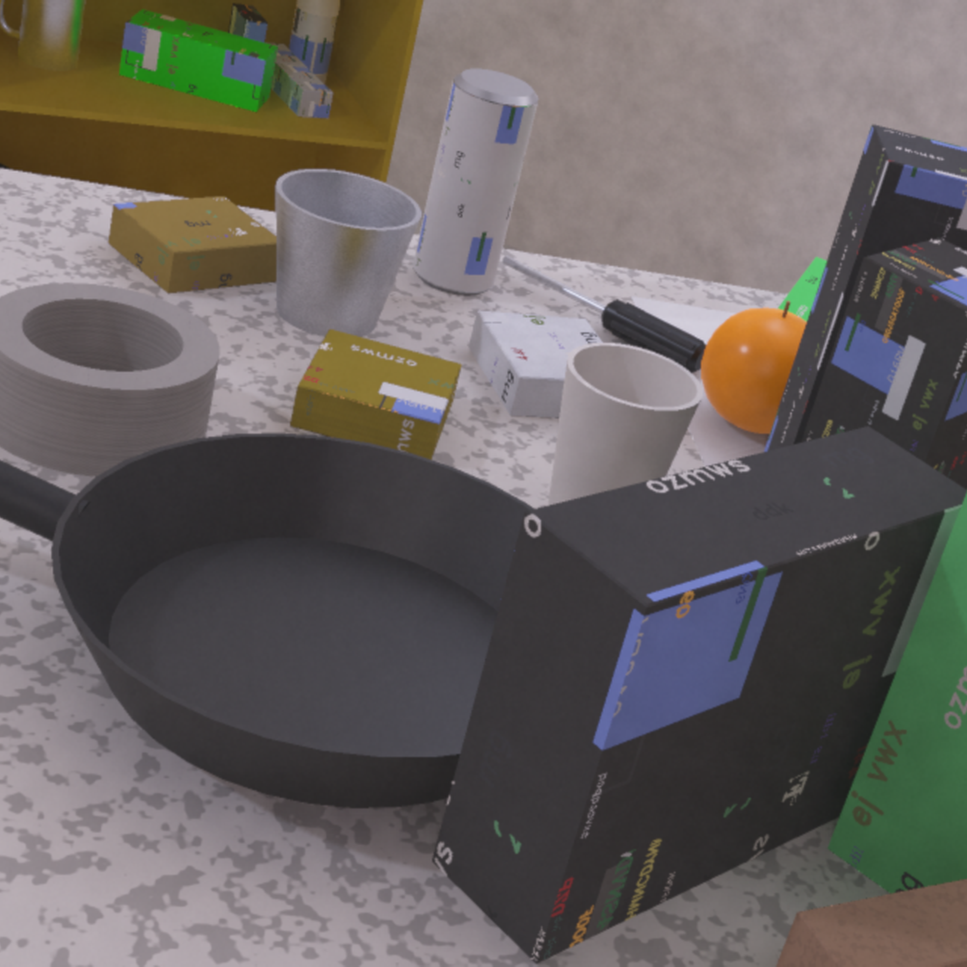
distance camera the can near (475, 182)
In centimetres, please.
Around 114.1 centimeters.
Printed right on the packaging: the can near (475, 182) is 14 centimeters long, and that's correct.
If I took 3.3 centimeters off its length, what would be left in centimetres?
10.7 centimeters.
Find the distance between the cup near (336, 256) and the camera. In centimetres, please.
Around 104.3 centimeters.
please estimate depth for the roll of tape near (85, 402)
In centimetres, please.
Around 86.2 centimeters.
